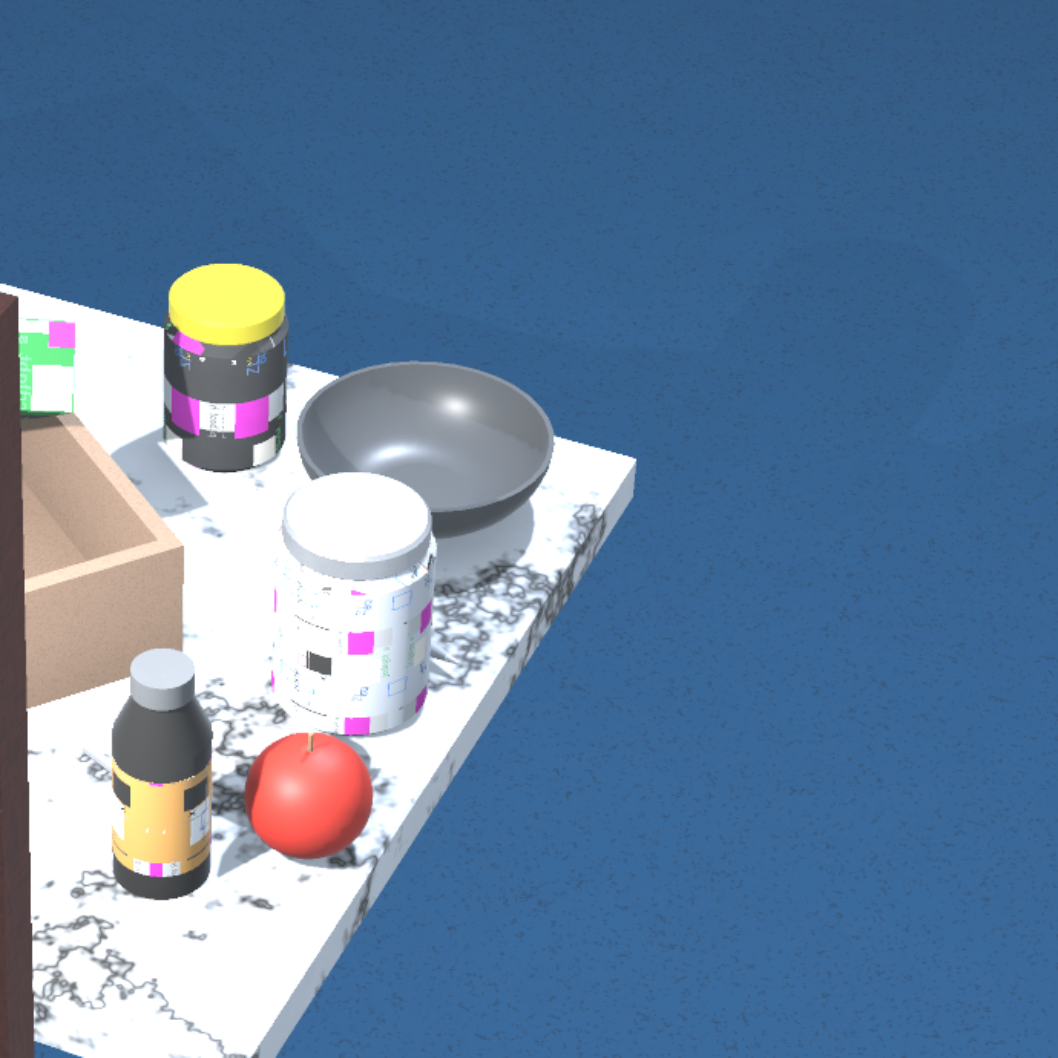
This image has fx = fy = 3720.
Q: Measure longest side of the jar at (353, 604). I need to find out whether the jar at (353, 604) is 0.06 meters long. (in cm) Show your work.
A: Distance from the camera ≈ 186.8 cm
Edges: (350, 735), (357, 473)
Span in the image = √((357 - 350)² + (735 - 473)²) = 262 px
Physical span = distance from the camera × span in the image / focal length = 186.8 × 262 / 3720 = 13.2 cm
